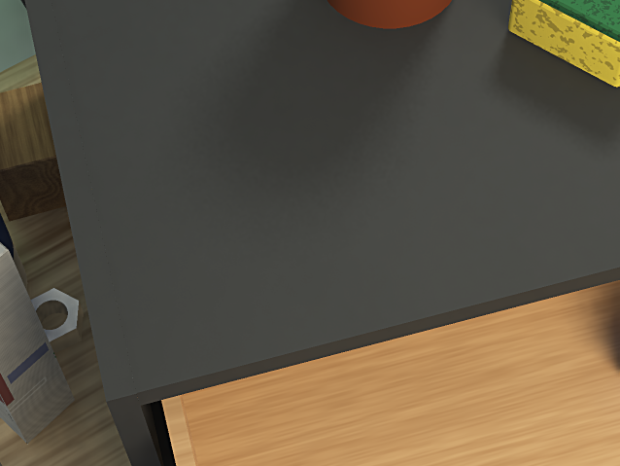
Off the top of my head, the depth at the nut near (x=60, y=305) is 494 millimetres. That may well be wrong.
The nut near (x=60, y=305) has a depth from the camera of 825 millimetres.
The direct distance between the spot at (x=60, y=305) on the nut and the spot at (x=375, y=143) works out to 293 millimetres.
